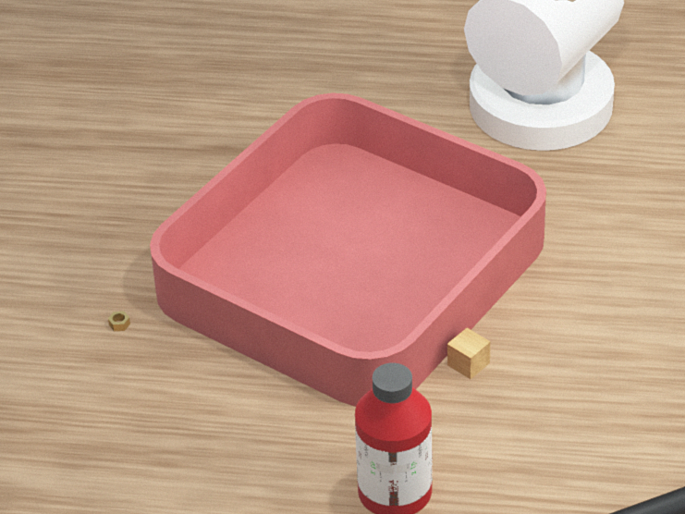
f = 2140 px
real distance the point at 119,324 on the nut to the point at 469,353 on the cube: 0.3m.
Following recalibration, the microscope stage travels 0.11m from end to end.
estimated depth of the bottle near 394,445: 1.61m.
